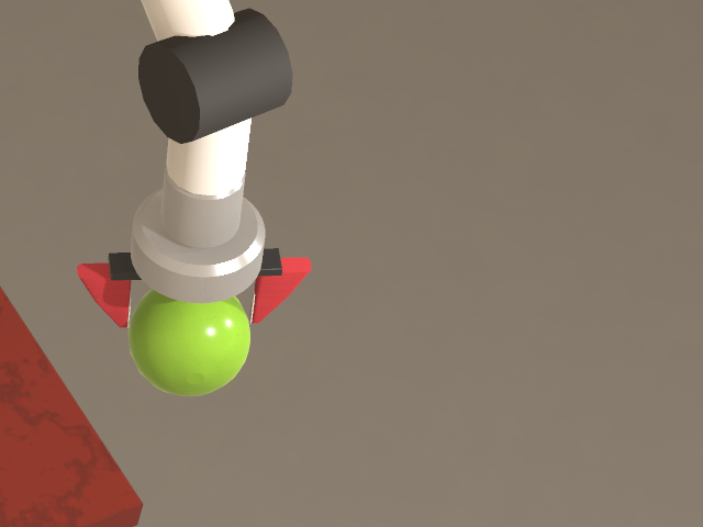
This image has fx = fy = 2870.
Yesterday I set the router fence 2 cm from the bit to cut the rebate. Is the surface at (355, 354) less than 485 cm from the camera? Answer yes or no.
yes
